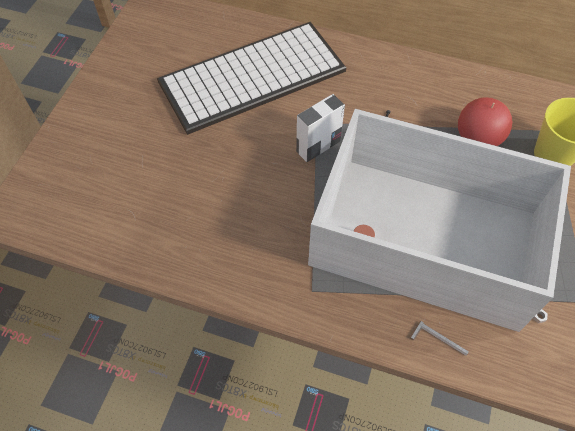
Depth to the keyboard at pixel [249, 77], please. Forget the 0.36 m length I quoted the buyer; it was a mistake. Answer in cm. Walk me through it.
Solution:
Physical size ~ 29.8 cm
Edge pixels: (172, 106), (327, 44)
Apparent size = sqrt((327 - 172)**2 + (106 - 44)**2) = 167 px
Focal length ~ 600 px
Depth = focal length * physical size / apparent size = 600 * 29.8 / 167 = 107.1 cm
